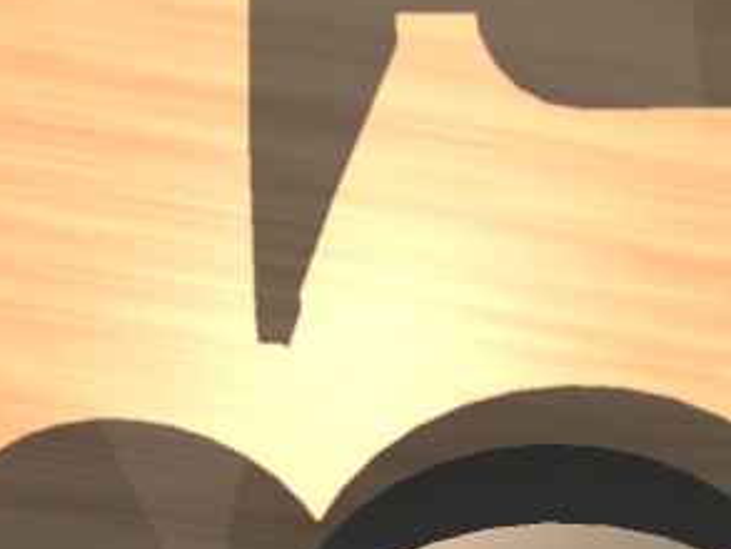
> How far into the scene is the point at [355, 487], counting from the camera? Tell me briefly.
The camera is separated from the point at [355, 487] by 7.1 in.
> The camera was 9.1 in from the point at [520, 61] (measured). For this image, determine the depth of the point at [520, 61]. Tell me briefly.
Along the camera's viewing axis, the point at [520, 61] is 9.1 in out.
